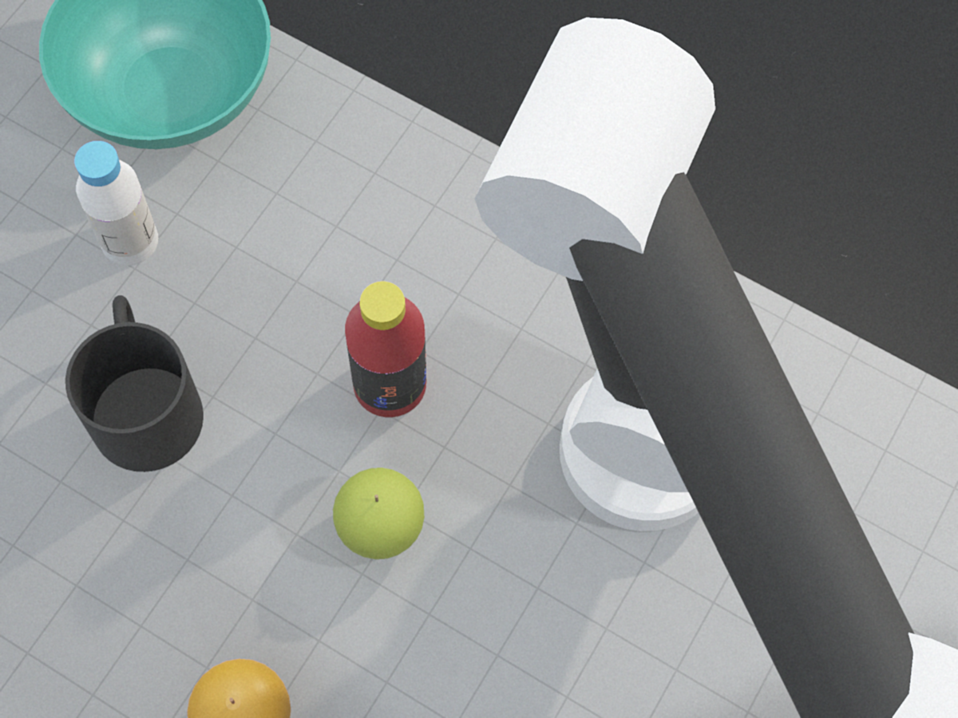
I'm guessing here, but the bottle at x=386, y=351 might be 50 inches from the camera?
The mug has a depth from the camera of 45 inches.
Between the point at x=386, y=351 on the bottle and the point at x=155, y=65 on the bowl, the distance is 15 inches.
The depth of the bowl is 49 inches.
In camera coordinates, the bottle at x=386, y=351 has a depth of 41 inches.
